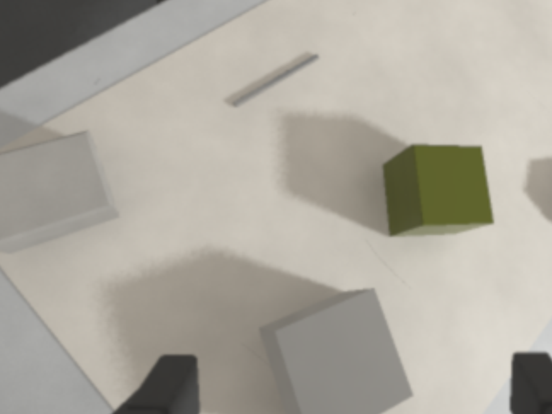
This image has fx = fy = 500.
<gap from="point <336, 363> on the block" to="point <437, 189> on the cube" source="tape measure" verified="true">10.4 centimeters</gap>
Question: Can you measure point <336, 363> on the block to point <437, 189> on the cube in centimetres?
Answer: In the real scene, point <336, 363> on the block and point <437, 189> on the cube are separated by 10.4 centimeters, point to point.

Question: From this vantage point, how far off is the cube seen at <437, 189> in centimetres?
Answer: The cube seen at <437, 189> has a depth from the camera of 26.6 centimeters.

